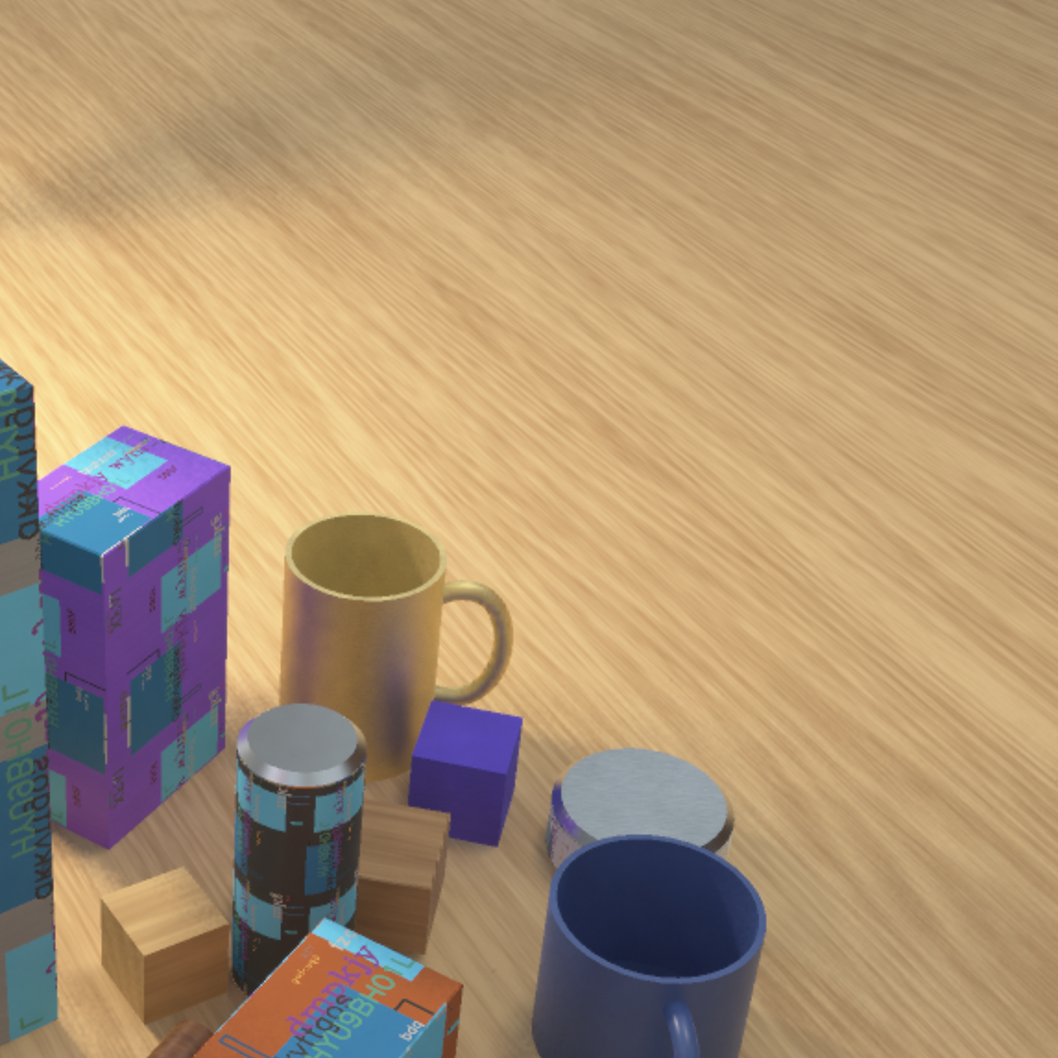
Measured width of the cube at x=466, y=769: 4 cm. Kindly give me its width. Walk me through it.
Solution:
Physical span ≈ 4.0 cm, as given
There's nothing to calculate: the width is 4.0 cm.
